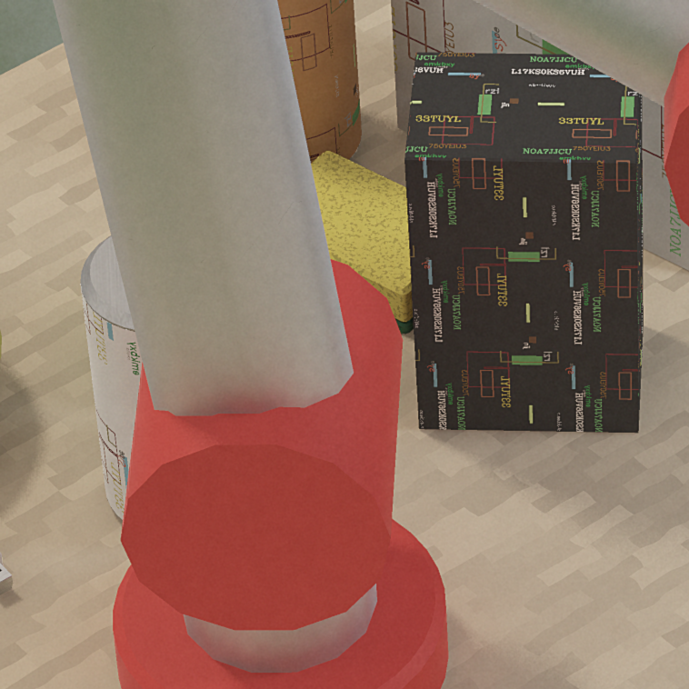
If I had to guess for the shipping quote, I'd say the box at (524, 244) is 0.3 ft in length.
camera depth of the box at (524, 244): 5.9 ft
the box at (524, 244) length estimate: 0.5 ft
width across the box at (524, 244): 0.3 ft
